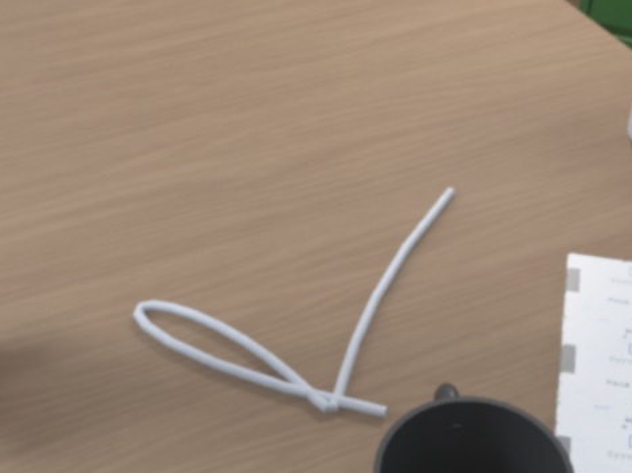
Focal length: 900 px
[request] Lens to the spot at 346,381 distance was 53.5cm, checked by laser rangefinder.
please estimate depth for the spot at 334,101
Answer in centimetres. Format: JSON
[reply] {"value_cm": 78.1}
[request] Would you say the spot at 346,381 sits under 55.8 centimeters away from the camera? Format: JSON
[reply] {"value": true}
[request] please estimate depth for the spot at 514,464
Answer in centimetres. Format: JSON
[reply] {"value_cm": 40.7}
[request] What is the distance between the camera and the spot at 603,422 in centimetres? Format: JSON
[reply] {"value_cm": 49.9}
